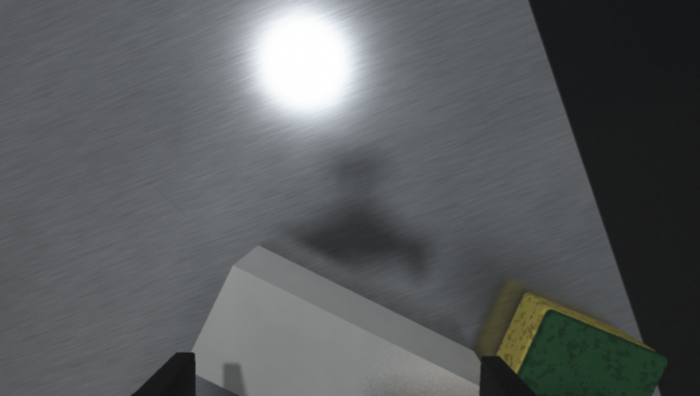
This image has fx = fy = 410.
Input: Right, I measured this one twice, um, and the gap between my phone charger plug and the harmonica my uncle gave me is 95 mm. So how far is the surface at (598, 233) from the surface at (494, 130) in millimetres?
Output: 83
